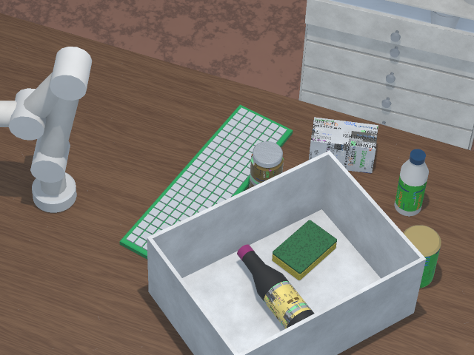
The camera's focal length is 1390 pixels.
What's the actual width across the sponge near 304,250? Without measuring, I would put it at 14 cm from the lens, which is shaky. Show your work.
Distance from the camera ≈ 265.6 cm
Edges: (291, 235), (317, 264)
Span in pixels = √((317 - 291)² + (264 - 235)²) = 39 px
Actual span = distance from the camera · span in pixels / focal length = 265.6 · 39 / 1390 = 7.5 cm
